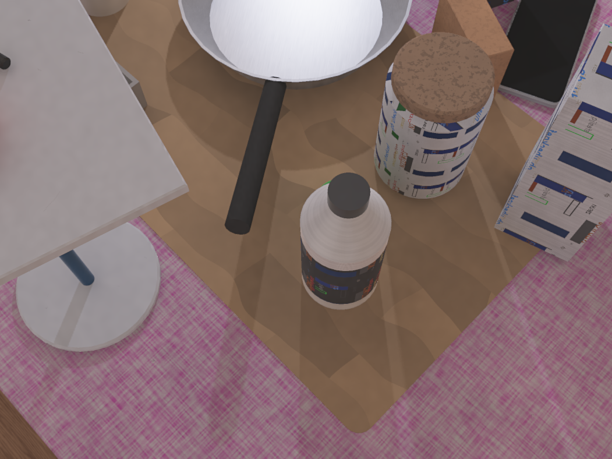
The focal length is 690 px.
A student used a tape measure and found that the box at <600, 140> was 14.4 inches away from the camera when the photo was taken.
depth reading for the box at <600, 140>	14.4 inches
